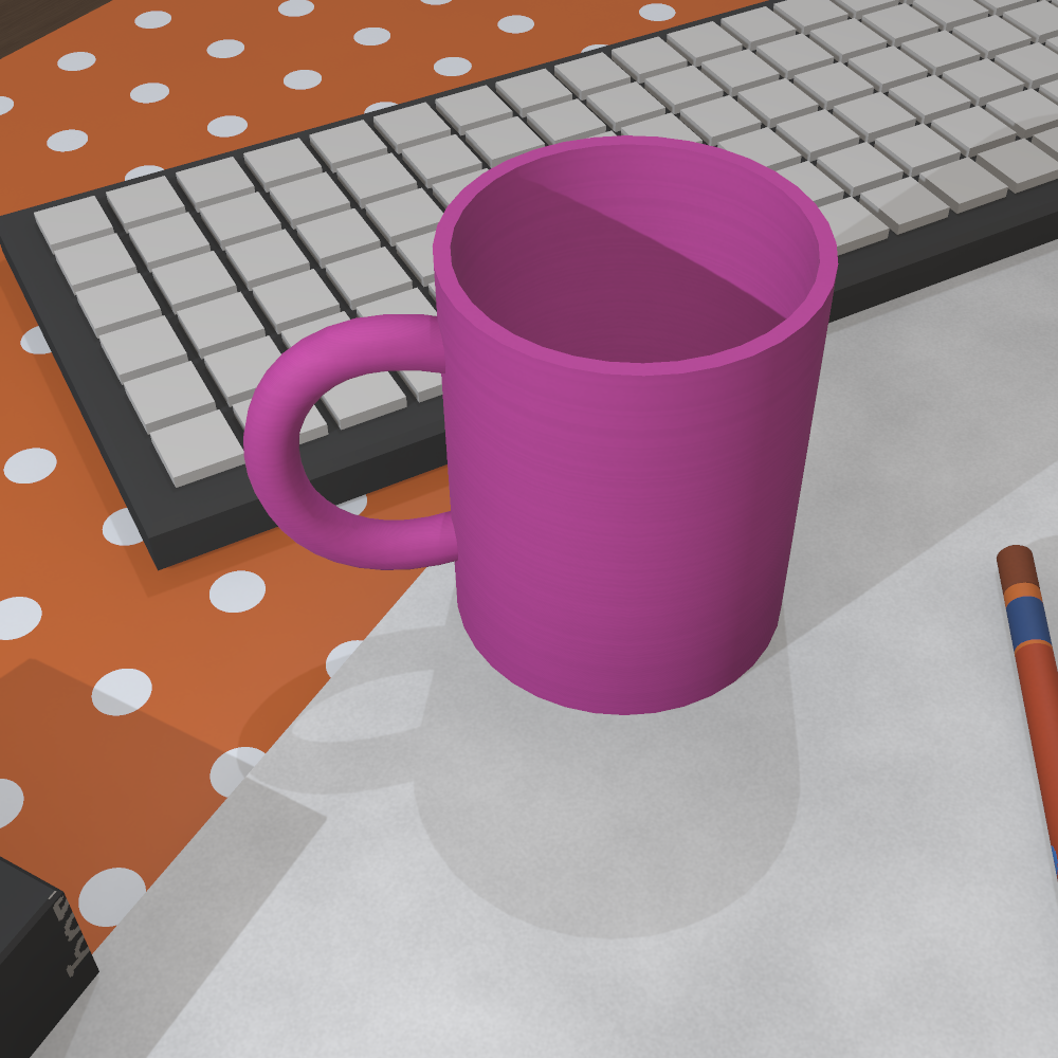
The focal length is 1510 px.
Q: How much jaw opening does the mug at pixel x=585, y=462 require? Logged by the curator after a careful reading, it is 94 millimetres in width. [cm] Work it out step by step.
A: Physical size ~ 9.4 cm, as given
So the width is 9.4 cm.
